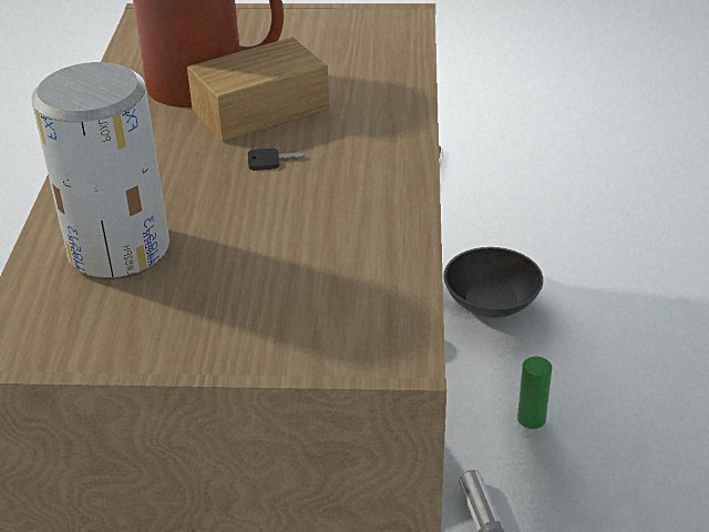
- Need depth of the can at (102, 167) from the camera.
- 0.648 m
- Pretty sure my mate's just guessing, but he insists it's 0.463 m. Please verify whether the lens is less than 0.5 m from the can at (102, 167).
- No
